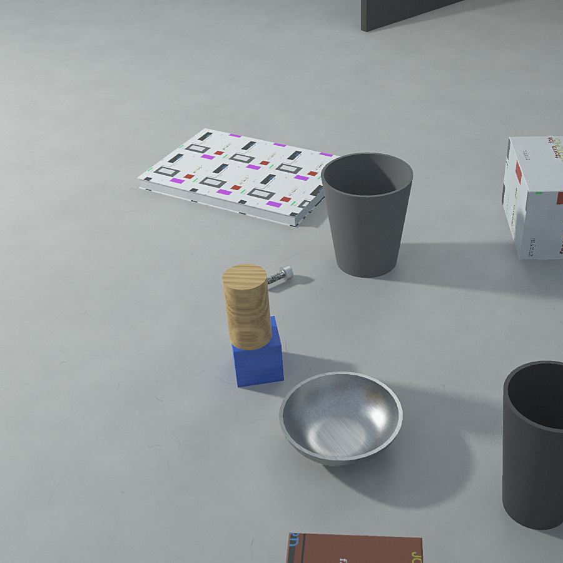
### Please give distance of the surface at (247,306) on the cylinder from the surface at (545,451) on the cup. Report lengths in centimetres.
26.2 cm

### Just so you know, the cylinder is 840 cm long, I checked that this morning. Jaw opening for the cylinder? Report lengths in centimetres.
3.5 cm

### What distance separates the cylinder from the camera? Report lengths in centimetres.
67.2 cm

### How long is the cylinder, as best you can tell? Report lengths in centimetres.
It looks closer to 7.3 cm, so I'd double-check that 840 cm.

